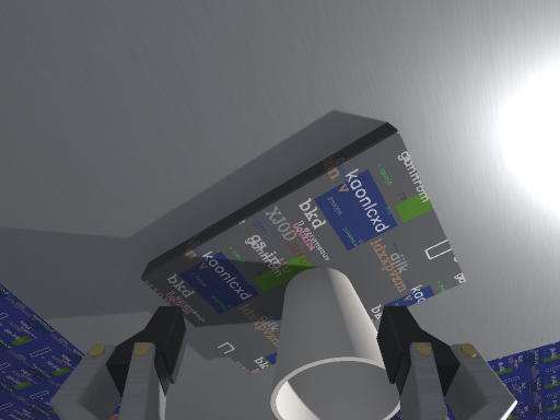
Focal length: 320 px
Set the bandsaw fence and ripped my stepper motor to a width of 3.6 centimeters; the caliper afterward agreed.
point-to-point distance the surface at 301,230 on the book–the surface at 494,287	19.3 centimeters.
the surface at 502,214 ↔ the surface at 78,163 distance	31.3 centimeters.
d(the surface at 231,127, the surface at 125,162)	7.8 centimeters.
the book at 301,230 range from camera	22.5 centimeters.
